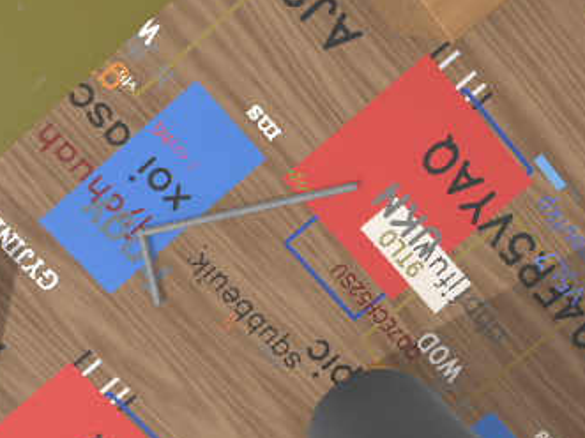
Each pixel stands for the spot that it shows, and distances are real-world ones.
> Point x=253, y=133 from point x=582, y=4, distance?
127 mm
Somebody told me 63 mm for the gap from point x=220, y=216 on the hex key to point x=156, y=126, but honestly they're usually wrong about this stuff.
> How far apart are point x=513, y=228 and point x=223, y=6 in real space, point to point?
138 mm
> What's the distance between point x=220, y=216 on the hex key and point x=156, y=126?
41 mm
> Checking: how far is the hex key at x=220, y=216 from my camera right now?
317 mm
